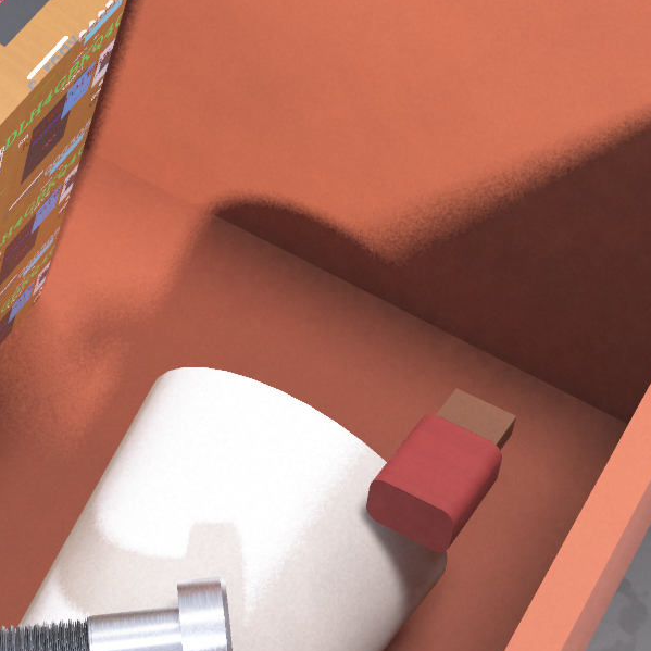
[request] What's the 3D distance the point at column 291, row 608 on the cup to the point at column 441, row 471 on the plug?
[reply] around 42 millimetres
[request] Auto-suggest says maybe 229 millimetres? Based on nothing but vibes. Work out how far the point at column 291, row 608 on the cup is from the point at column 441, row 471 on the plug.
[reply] around 42 millimetres
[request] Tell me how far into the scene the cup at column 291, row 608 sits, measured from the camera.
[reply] around 336 millimetres
